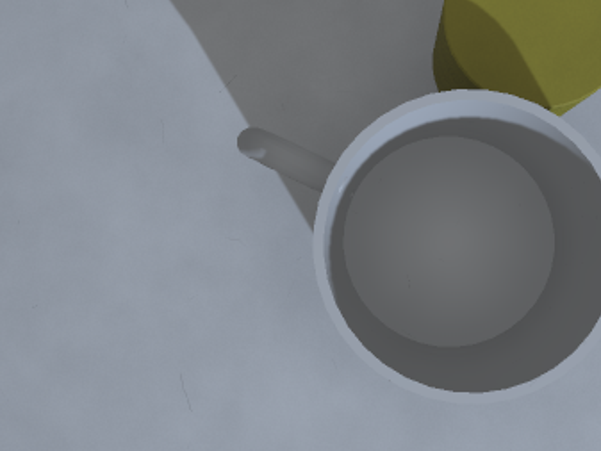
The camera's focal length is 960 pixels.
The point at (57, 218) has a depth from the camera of 38.8 cm.
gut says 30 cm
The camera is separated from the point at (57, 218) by 38.8 cm.
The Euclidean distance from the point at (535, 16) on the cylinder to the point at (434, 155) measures 9.2 cm.
